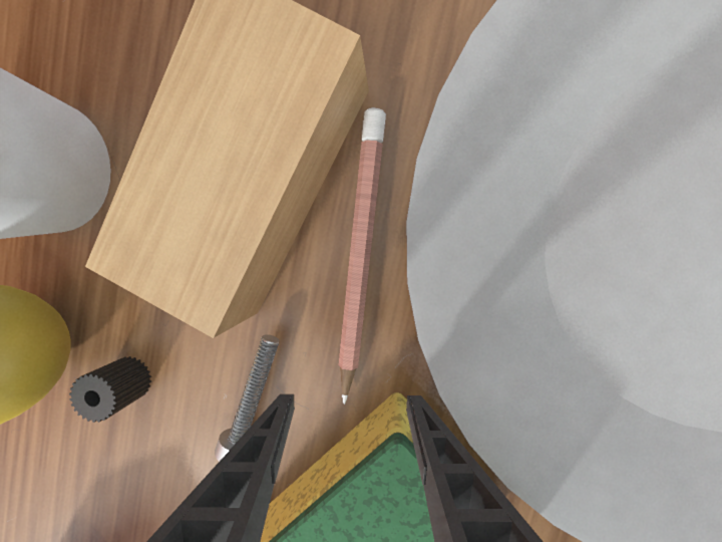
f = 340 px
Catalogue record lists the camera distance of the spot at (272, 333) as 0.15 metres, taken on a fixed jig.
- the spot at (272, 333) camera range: 0.15 metres
